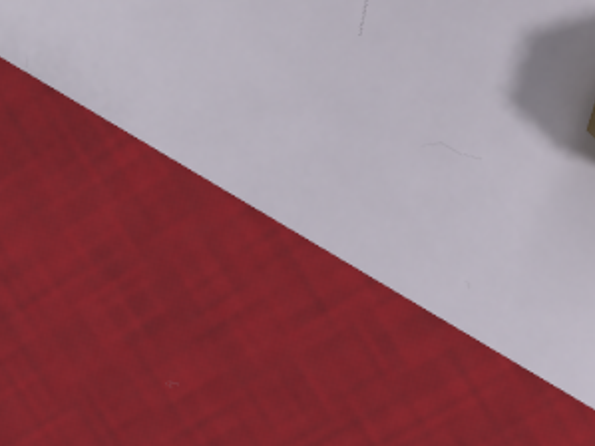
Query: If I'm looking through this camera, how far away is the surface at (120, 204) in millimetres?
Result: 138mm.
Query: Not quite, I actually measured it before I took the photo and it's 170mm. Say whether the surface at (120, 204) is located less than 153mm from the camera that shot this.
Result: No.
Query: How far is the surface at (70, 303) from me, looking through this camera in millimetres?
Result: 172mm.
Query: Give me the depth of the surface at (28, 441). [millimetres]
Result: 175mm.
